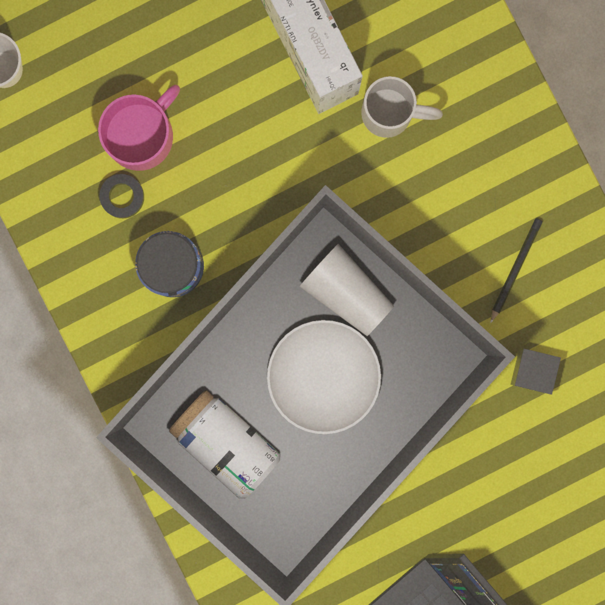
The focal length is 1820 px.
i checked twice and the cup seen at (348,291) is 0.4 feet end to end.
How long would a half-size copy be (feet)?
That comes to 0.2 feet.

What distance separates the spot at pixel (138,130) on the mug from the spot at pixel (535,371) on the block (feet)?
I get 2.3 feet.

